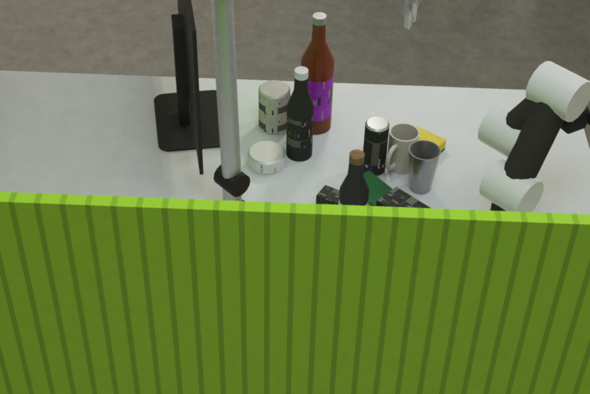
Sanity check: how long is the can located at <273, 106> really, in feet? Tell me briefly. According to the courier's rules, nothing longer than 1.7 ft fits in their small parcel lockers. 0.4 ft.
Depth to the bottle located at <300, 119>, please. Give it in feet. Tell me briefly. About 7.5 ft from the camera.
